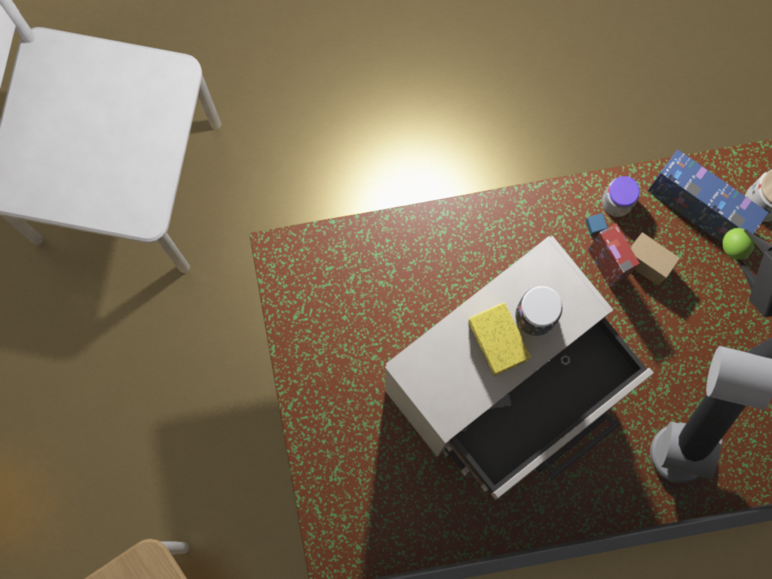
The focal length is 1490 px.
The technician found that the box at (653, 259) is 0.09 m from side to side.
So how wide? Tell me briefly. 0.09 m wide.
